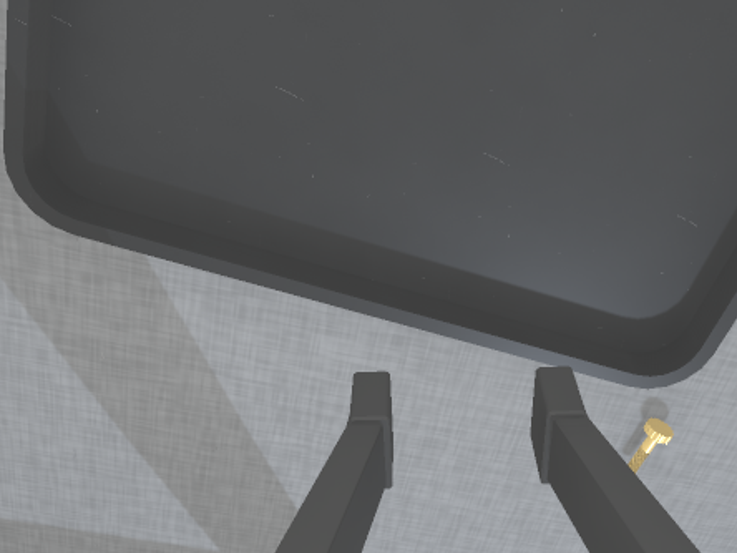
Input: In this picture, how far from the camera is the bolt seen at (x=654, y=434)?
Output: About 0.353 meters
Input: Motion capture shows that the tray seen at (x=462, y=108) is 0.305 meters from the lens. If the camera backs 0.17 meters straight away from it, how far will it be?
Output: 0.475 meters
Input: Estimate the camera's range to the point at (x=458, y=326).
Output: About 0.332 meters
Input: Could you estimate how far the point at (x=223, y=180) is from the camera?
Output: About 0.327 meters
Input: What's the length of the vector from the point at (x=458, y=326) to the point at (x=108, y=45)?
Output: About 0.184 meters
